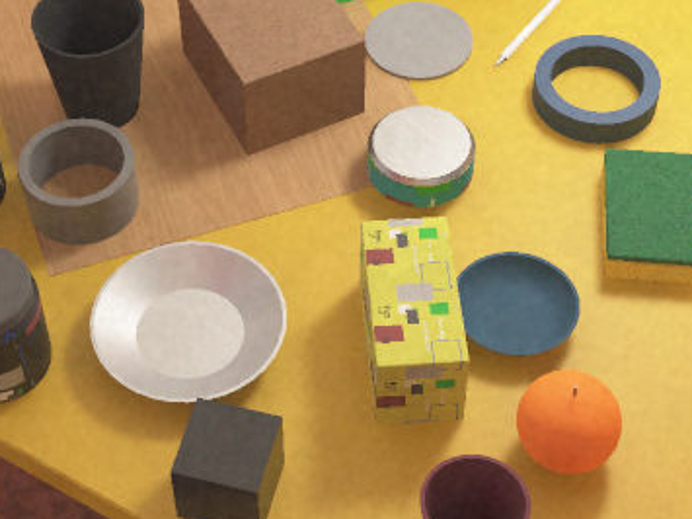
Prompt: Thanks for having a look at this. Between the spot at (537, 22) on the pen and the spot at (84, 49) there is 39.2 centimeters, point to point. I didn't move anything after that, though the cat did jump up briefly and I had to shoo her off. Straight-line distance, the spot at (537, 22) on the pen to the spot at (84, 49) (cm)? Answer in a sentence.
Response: Going straight from the spot at (537, 22) on the pen to the spot at (84, 49) covers 39.2 cm.

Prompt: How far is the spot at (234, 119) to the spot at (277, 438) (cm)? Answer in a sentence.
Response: Between the spot at (234, 119) and the spot at (277, 438), the distance is 32.4 cm.

